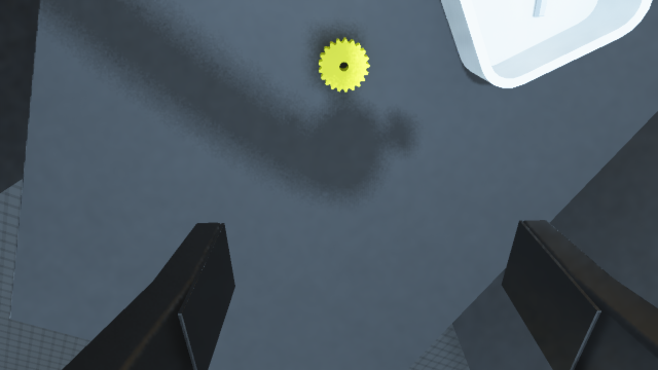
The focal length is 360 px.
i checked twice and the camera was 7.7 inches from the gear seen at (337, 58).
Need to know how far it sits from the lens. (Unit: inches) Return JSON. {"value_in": 7.7}
